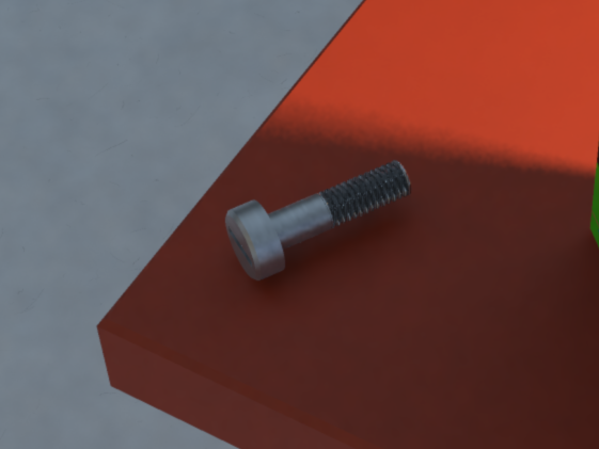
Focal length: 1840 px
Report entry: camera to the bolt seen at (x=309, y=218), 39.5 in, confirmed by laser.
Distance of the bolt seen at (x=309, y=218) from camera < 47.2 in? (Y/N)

Y.

